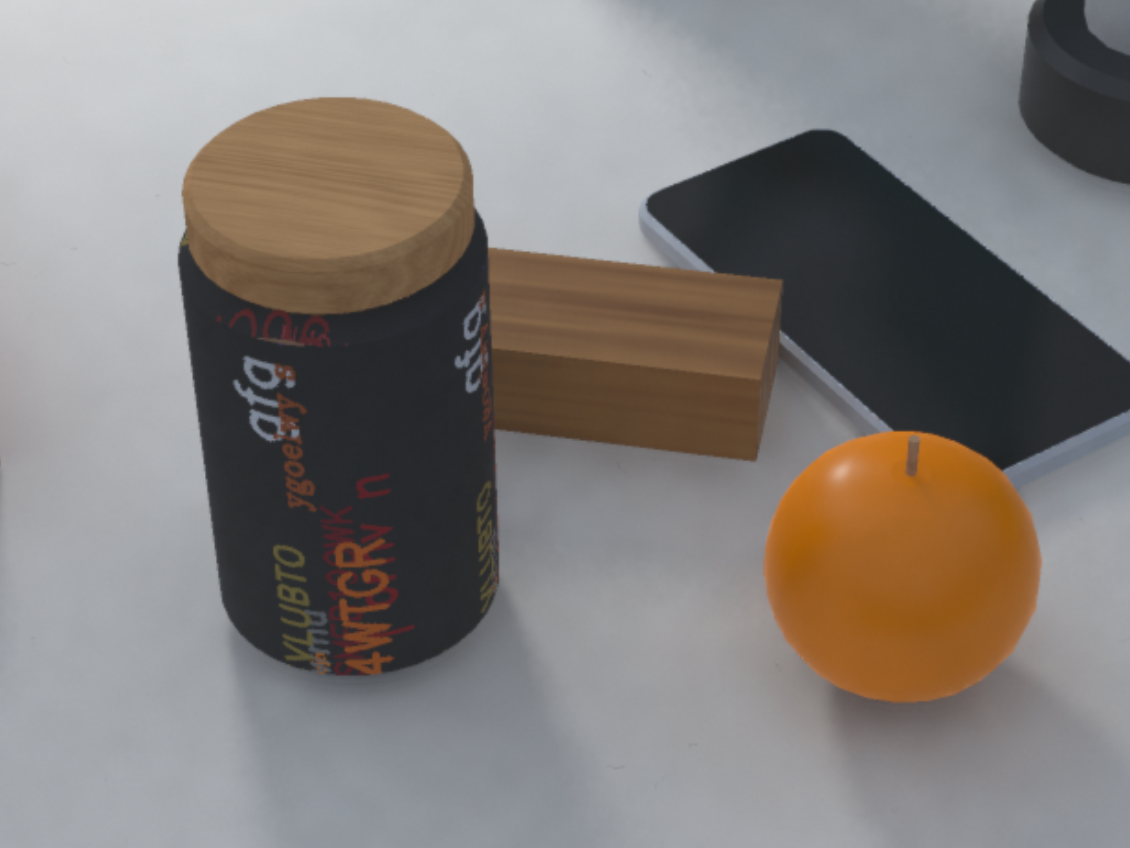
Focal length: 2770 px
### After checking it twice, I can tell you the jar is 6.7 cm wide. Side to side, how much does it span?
6.7 cm wide.

